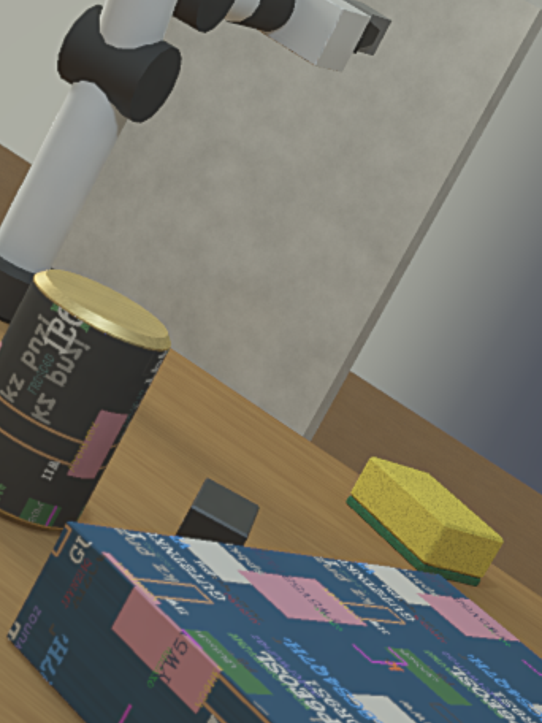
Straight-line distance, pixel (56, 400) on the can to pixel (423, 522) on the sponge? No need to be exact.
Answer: 36 cm.
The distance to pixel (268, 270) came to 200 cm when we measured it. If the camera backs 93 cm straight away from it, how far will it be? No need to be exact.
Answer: 293 cm.
